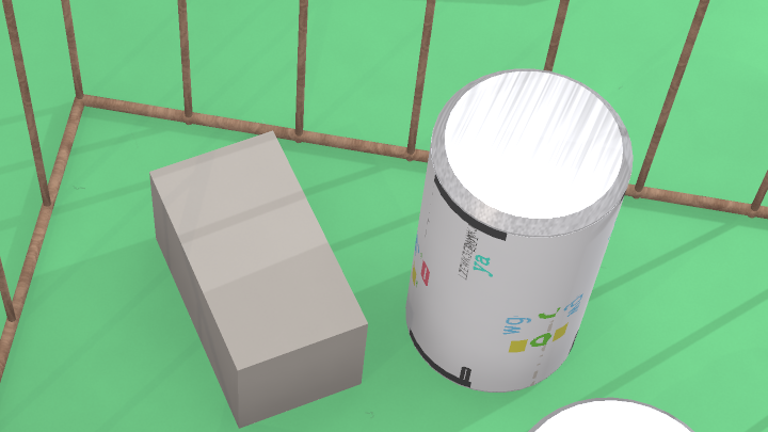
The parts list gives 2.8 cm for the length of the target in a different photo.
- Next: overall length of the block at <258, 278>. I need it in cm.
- Approximately 10.1 cm
